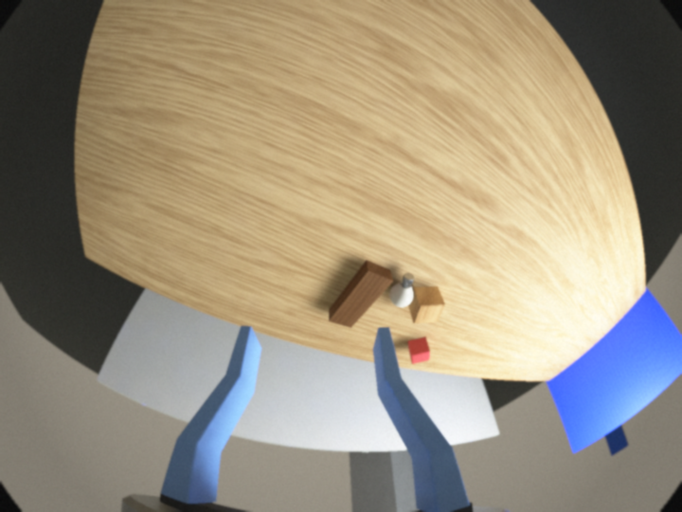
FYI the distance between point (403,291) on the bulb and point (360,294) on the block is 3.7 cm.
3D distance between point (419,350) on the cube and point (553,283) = 20.2 cm
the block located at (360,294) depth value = 21.6 cm
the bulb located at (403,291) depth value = 21.3 cm
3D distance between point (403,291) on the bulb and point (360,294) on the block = 3.7 cm
